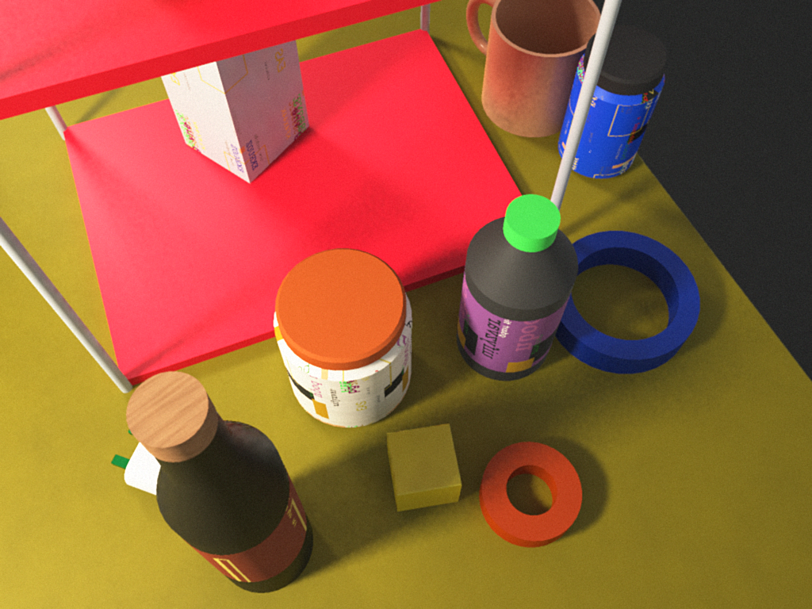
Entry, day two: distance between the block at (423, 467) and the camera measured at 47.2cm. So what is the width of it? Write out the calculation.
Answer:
Distance from the camera ≈ 47.2 cm (given)
Edge pixels: (391, 472), (456, 461)
Size in pixels = √((456 − 391)² + (472 − 461)²) = 66 px
Focal length ≈ 780 px
True size = distance from the camera × size in pixels / focal length = 47.2 × 66 / 780 = 4.0 cm
